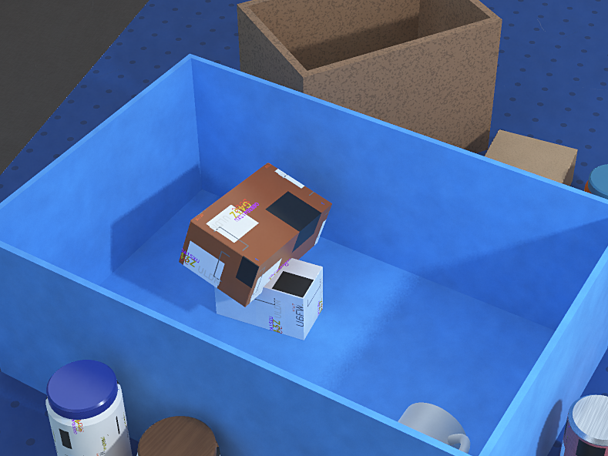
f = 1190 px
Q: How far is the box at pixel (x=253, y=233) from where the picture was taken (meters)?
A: 1.38
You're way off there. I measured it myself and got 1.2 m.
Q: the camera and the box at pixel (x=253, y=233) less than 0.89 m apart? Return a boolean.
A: false
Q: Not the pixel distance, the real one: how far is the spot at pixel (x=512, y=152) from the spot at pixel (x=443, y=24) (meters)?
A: 0.19
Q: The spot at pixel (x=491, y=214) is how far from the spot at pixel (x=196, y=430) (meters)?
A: 0.38
